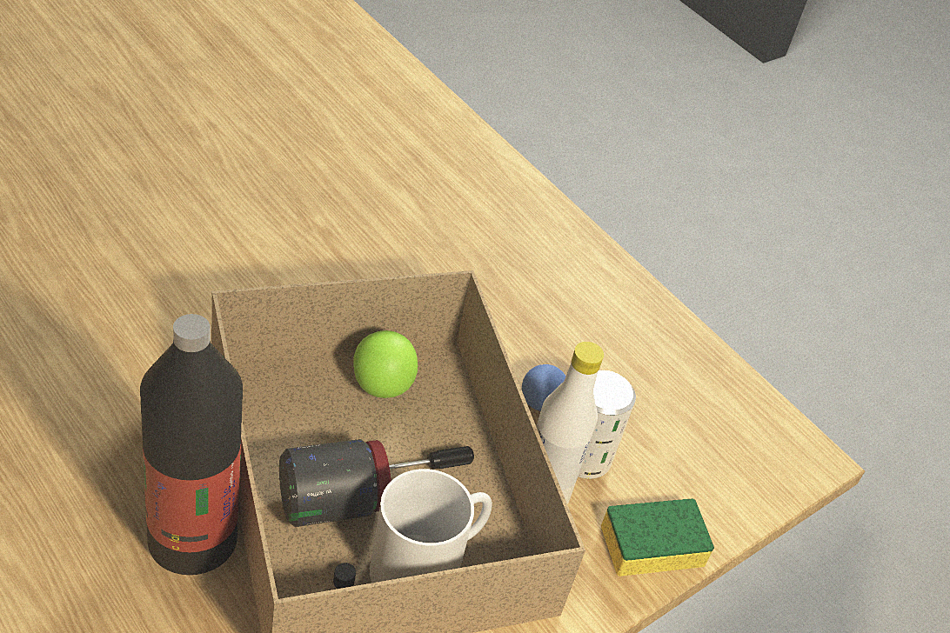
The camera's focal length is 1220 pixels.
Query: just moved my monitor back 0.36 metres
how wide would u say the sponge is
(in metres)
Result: 0.08
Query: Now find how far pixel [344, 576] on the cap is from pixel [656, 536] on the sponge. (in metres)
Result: 0.34
